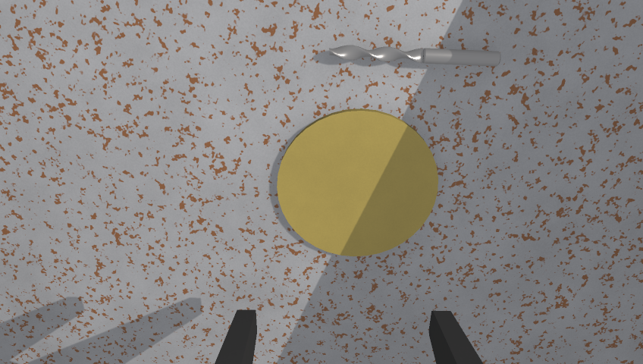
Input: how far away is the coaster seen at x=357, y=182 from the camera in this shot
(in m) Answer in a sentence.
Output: The camera is separated from the coaster seen at x=357, y=182 by 0.245m.
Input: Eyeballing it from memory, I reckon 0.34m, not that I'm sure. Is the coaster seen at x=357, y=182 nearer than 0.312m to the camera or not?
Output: yes
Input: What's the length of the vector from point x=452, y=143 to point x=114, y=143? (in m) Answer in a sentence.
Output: Between point x=452, y=143 and point x=114, y=143, the distance is 0.184m.
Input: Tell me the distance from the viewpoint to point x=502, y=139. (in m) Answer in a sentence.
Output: Point x=502, y=139 has a depth from the camera of 0.238m.
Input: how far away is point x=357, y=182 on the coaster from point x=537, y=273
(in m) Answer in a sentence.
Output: The Euclidean distance from point x=357, y=182 on the coaster to point x=537, y=273 measures 0.131m.
